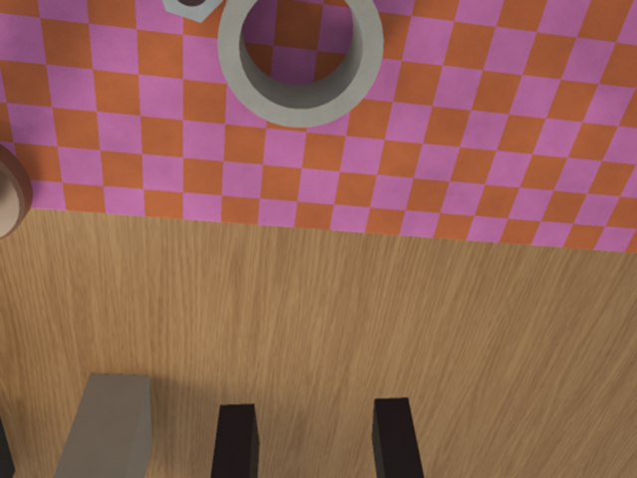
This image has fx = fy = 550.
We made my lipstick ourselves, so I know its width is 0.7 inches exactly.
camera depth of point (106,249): 56 inches
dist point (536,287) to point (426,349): 14.8 inches
